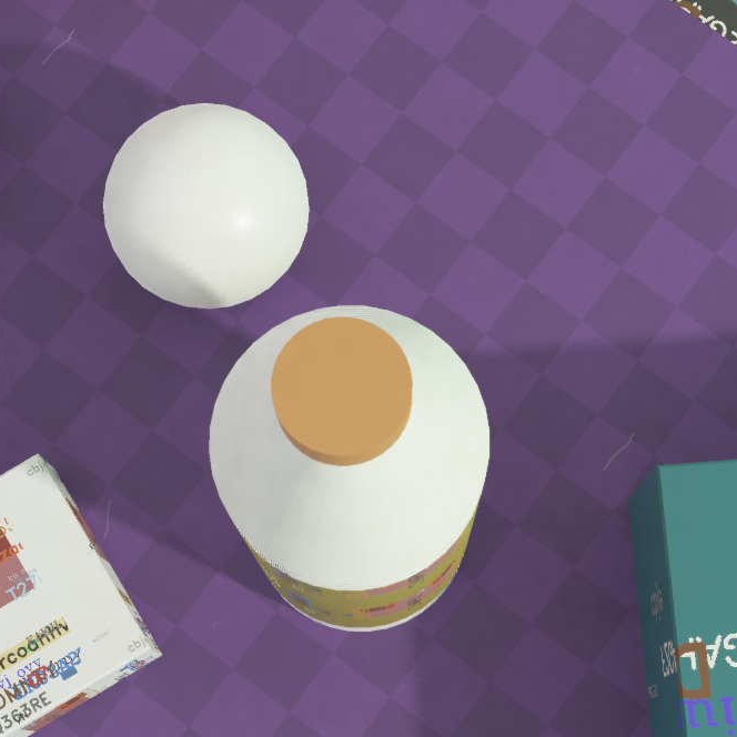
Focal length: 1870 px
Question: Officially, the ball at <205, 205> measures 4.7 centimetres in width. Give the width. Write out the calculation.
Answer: Real size ≈ 4.7 cm (given)
Answer: 4.7 cm
